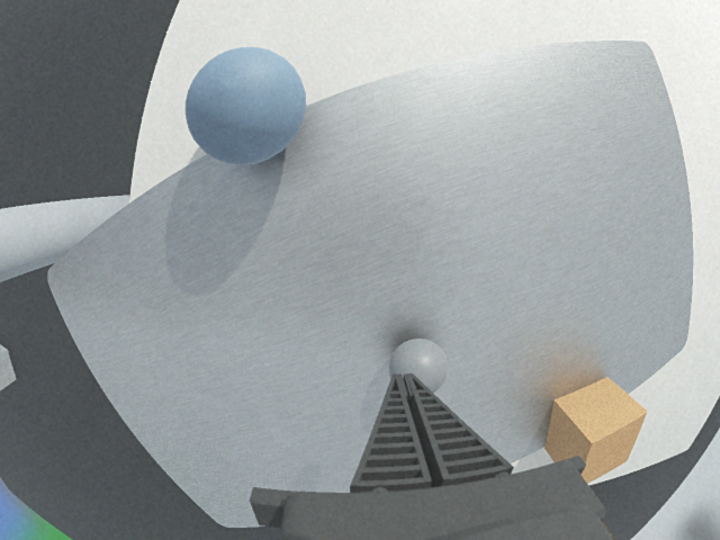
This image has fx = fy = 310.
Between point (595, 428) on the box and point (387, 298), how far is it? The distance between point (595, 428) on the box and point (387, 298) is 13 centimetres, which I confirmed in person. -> 13 centimetres, going by the figure you gave.
